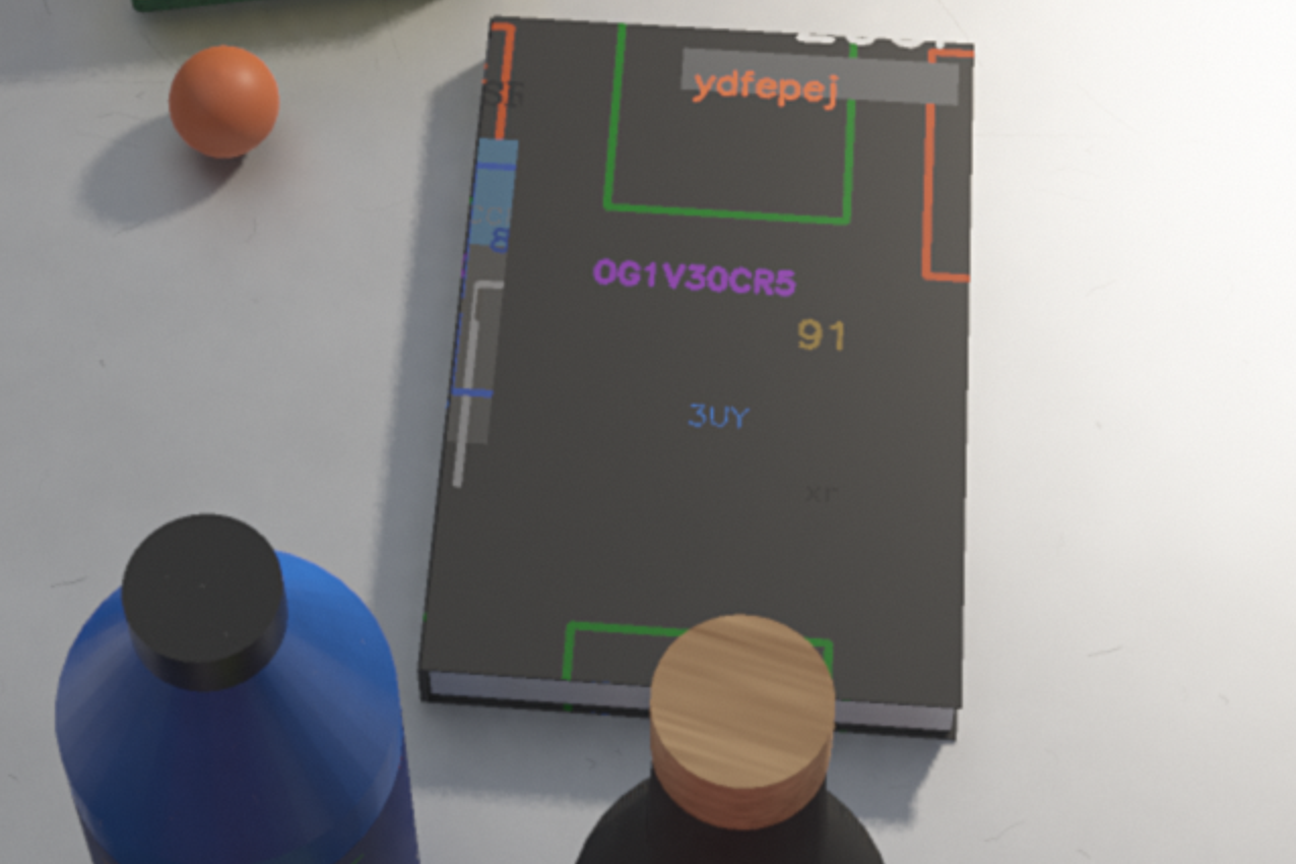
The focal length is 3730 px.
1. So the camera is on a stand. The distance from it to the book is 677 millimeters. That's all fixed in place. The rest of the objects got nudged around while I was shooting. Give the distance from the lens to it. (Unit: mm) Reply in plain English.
The stated value is 677 millimeters.
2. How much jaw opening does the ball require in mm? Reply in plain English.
21 millimeters
